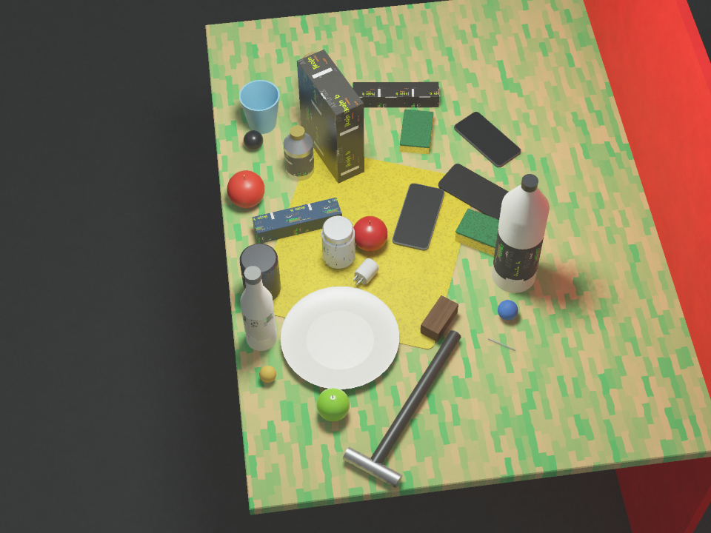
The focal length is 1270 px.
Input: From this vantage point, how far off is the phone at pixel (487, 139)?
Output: 8.9 feet
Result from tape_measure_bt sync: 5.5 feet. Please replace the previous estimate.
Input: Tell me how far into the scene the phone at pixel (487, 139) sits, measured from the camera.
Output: 5.5 feet
